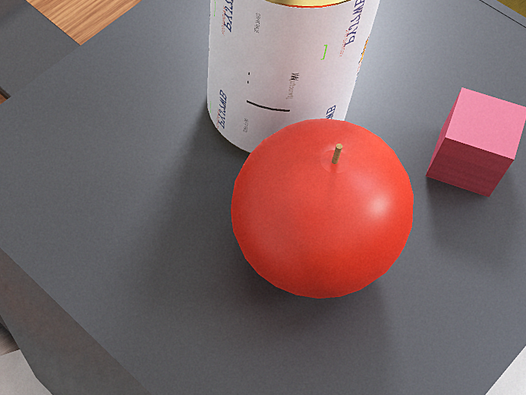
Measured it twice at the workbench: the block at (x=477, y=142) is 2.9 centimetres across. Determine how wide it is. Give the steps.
True size: about 2.9 cm (from the question)
There's nothing to calculate: the width is 2.9 cm.
